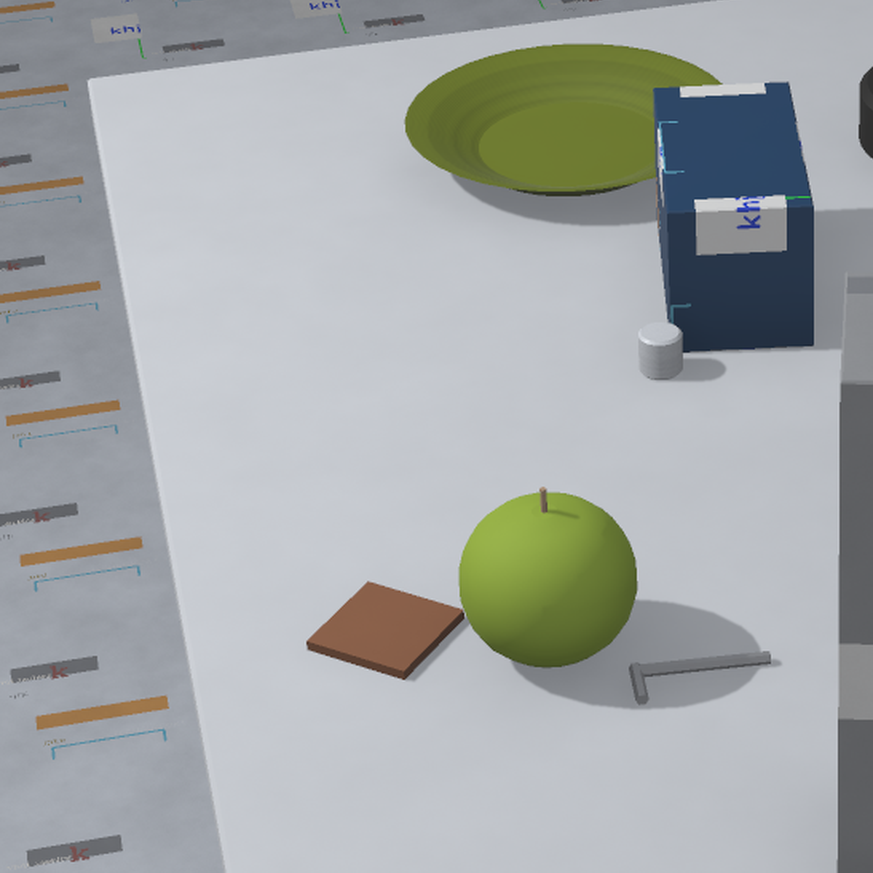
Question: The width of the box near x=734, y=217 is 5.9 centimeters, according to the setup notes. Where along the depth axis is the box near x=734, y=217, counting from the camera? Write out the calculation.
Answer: Actual span ≈ 5.9 cm, as given
Edges: (659, 220), (813, 213)
Apparent span = √((813 - 659)² + (220 - 213)²) = 154 px
Focal length ≈ 3020 px
Distance from the camera = focal length · actual span / apparent span = 3020 · 5.9 / 154 = 115.7 cm
